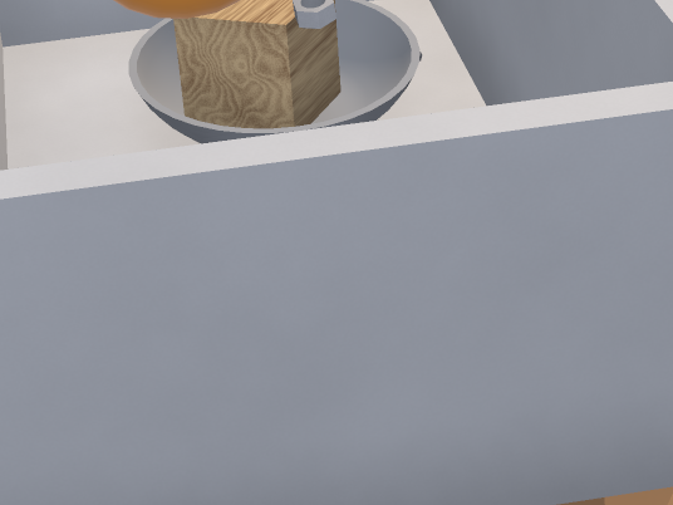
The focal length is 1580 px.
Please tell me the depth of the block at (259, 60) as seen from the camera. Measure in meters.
Approximately 0.535 m
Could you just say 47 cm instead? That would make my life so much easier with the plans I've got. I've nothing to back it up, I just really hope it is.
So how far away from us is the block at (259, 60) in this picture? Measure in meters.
Approximately 0.535 m
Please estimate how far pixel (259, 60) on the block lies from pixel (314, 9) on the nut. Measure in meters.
Approximately 0.028 m
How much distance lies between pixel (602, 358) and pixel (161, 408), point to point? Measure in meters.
Approximately 0.11 m
